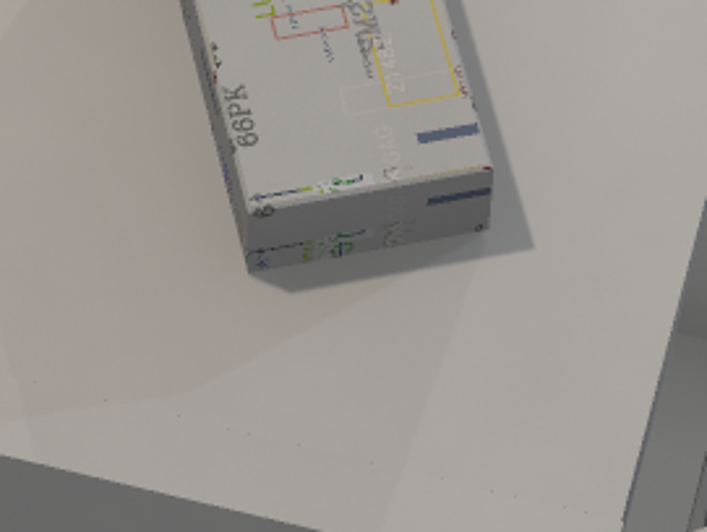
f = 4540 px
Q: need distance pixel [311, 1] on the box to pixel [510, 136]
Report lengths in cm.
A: 4.7
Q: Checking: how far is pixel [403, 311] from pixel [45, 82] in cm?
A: 8.6
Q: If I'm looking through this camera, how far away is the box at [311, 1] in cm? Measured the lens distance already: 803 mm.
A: 80.3
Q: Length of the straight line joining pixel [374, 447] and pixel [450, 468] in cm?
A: 1.4
